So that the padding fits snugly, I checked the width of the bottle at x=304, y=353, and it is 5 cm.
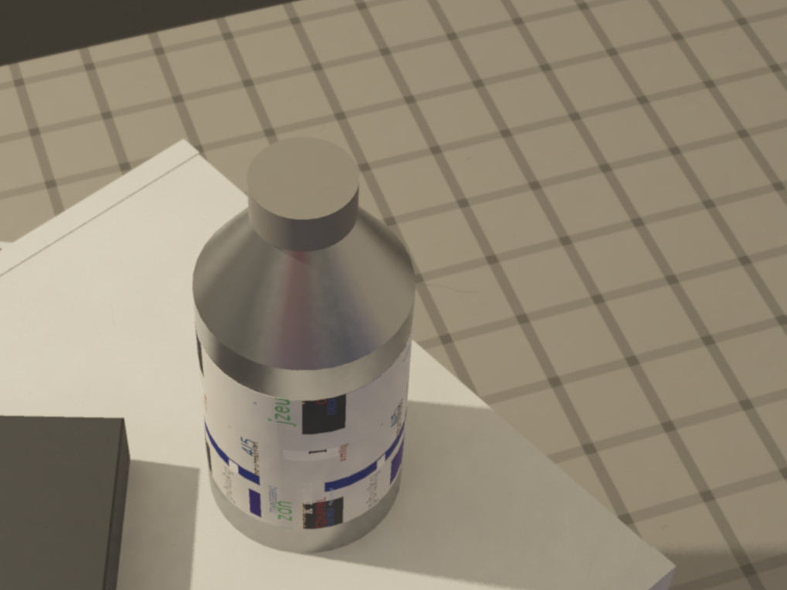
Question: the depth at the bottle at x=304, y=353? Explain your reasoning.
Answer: Physical size = 5.0 cm (given)
Edges: (197, 345), (411, 345)
Size in the image = 411 − 197 = 214 px
Focal length ≈ 1690 px
Depth = focal length × physical size ÷ size in the image = 1690 × 5.0 ÷ 214 = 39.5 cm
